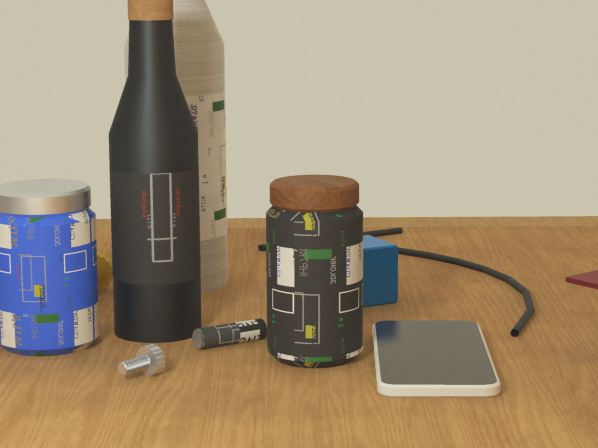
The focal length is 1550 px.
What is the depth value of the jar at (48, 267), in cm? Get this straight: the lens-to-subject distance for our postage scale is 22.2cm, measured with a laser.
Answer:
Roughly 98.9 centimeters from the viewpoint.
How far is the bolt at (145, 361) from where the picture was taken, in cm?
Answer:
About 95.4 centimeters from the camera.
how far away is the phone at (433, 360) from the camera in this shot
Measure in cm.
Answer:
Around 96.3 centimeters.
